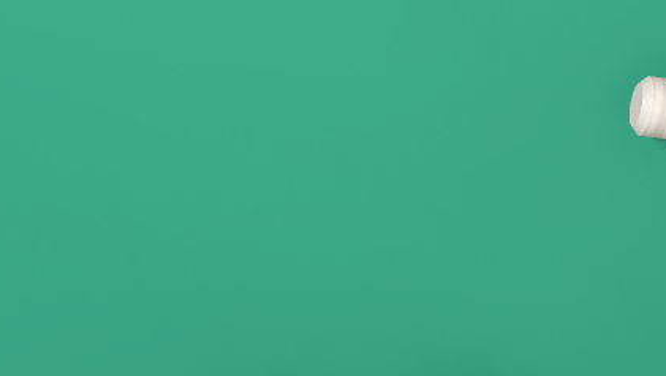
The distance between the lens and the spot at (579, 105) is 8.9 centimetres.
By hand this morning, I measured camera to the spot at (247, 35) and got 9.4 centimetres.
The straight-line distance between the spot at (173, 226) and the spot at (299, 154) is 2.3 centimetres.
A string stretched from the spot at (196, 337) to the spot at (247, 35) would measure 4.9 centimetres.
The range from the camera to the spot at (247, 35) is 9.4 centimetres.
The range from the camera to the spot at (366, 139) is 9.6 centimetres.
